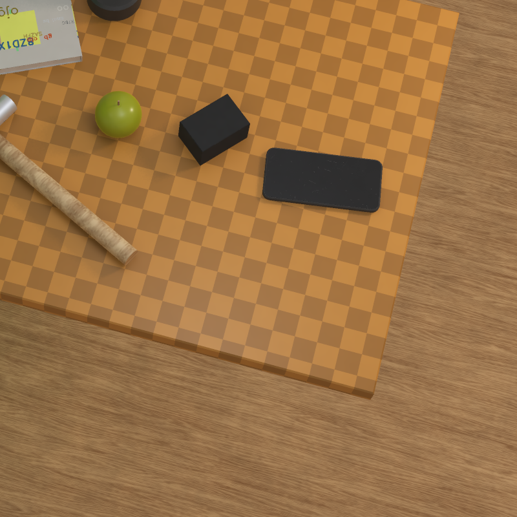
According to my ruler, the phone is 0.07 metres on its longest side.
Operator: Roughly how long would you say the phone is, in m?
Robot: 0.07 metres
